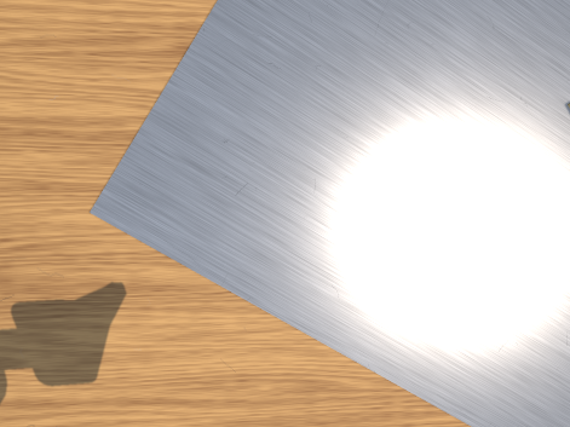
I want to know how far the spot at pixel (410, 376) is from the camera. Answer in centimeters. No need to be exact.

Approximately 34 cm

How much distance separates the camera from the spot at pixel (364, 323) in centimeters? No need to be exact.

Approximately 34 cm

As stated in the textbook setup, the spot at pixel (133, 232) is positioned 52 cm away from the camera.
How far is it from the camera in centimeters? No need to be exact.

52 cm

